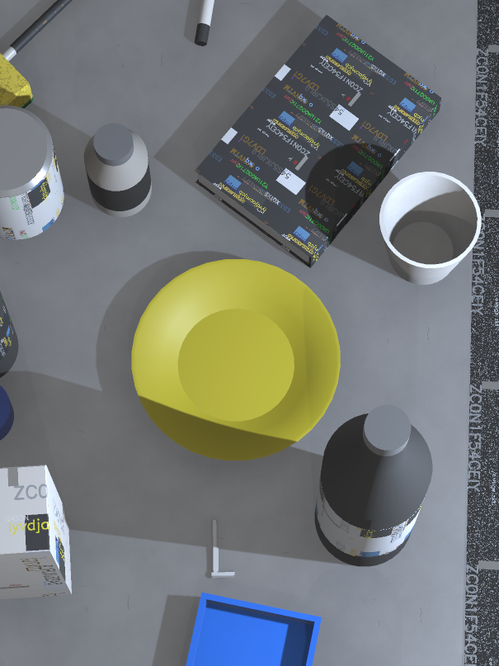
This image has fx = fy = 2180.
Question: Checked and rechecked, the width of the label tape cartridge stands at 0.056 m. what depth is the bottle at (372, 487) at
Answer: 1.46 m

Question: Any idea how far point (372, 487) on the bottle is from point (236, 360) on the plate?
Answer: 0.28 m

